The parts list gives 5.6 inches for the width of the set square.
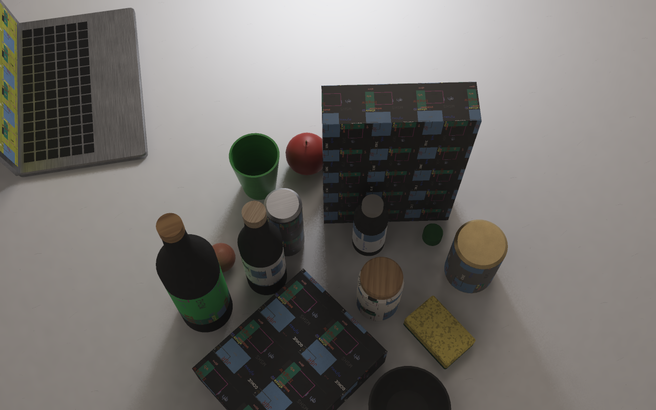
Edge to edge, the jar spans 2.5 inches.
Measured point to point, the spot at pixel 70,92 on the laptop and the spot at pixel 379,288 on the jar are 24.8 inches apart.
